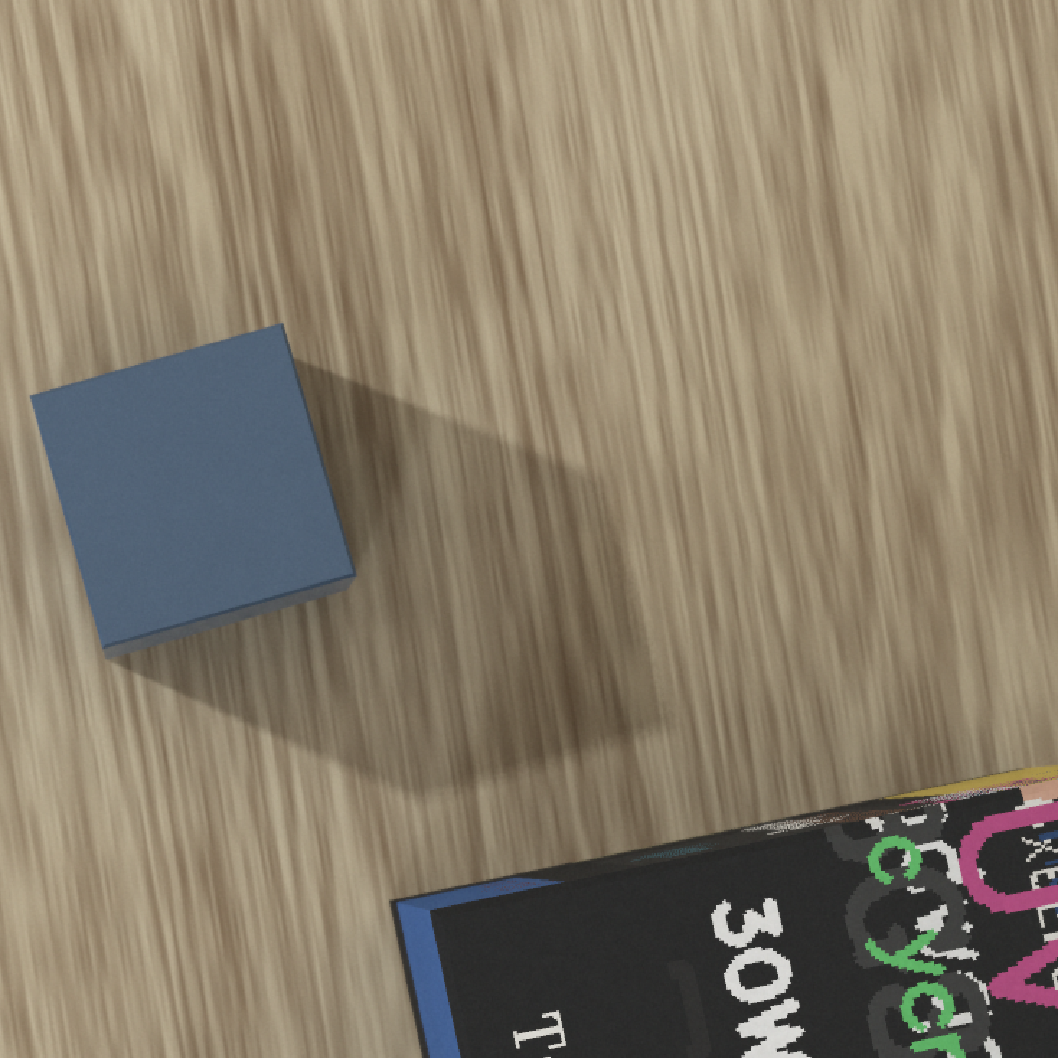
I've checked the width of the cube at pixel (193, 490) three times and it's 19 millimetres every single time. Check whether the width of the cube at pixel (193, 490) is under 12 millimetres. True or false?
False.

